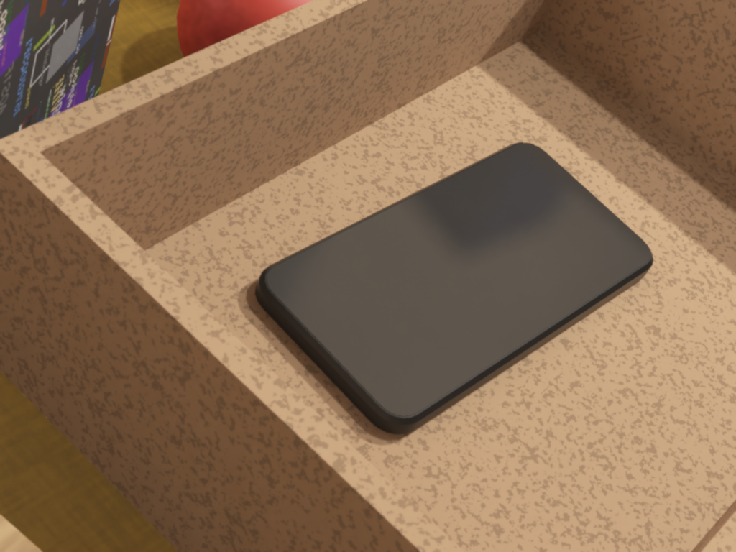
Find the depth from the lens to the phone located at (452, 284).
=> Along the camera's viewing axis, the phone located at (452, 284) is 45.9 centimeters out.
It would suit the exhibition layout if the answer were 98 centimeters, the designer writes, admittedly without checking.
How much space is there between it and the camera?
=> Along the camera's viewing axis, the phone located at (452, 284) is 45.9 centimeters out.
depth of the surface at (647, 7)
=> The depth of the surface at (647, 7) is 55 centimeters.
